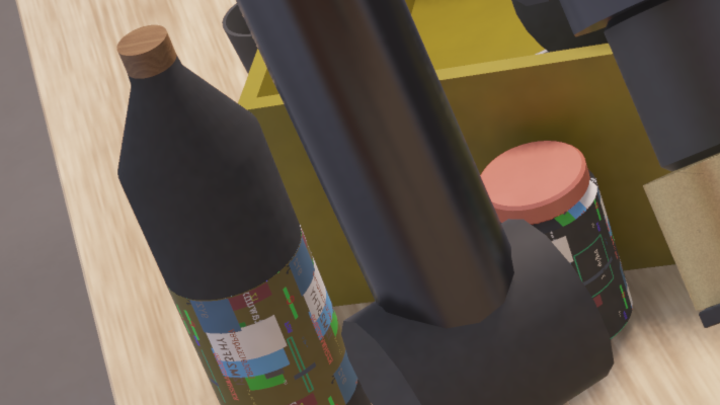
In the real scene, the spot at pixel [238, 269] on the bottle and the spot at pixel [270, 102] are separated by 6.9 inches, point to point.
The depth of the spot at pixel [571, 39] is 56.4 inches.
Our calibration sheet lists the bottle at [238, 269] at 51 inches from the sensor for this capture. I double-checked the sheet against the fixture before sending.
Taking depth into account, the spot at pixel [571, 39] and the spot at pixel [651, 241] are 5.6 inches apart.
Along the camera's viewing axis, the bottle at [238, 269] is 51 inches out.
